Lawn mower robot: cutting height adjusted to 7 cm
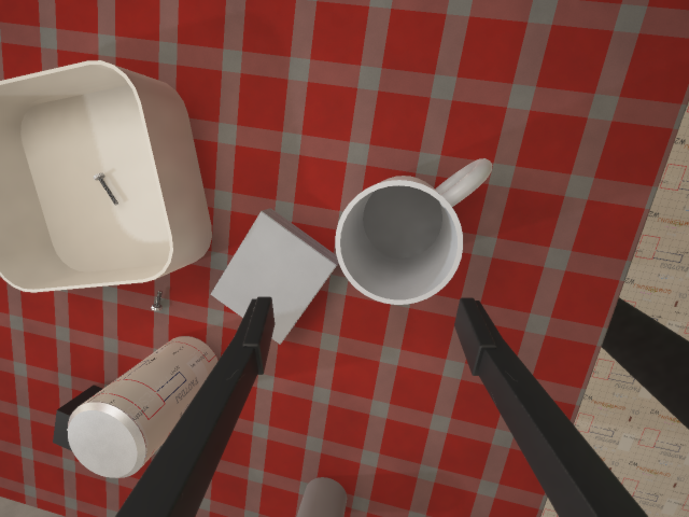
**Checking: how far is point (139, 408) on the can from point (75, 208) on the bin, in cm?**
~21.7 cm

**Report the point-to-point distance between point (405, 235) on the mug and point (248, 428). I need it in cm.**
~26.7 cm

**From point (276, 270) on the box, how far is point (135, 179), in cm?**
~16.4 cm

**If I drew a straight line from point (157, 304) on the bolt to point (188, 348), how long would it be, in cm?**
~5.8 cm

